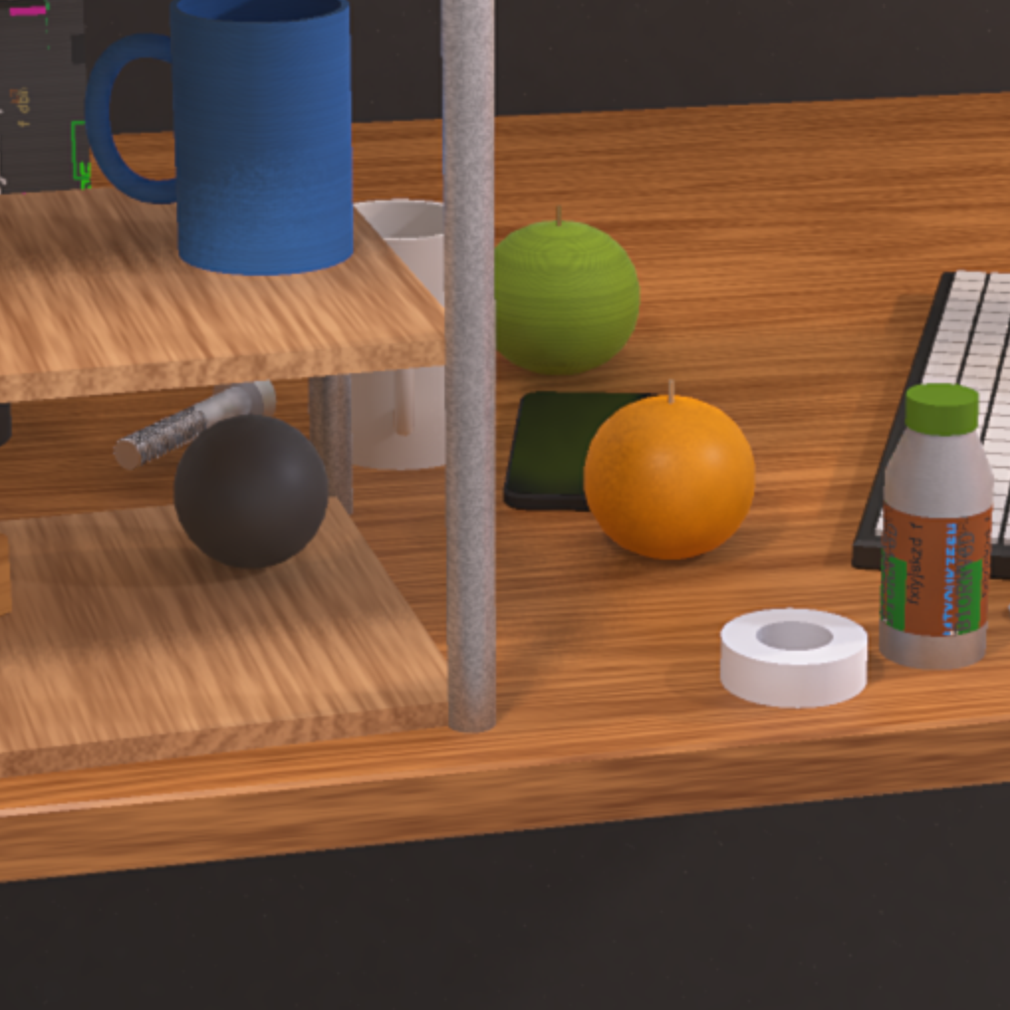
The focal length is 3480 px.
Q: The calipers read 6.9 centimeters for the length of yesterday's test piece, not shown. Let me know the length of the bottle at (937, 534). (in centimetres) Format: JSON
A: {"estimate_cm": 12}
